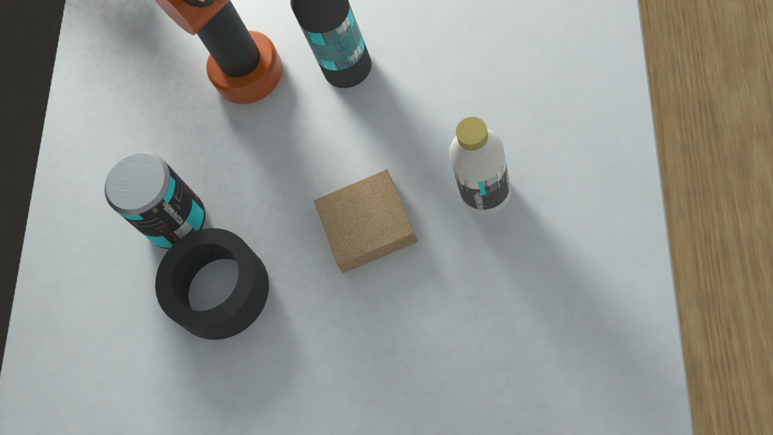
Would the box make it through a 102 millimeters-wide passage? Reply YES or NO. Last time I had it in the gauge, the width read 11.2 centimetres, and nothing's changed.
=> NO
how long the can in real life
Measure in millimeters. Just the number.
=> 140
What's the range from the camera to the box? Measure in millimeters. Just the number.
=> 1250
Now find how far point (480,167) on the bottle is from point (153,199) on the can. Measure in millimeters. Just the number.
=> 431
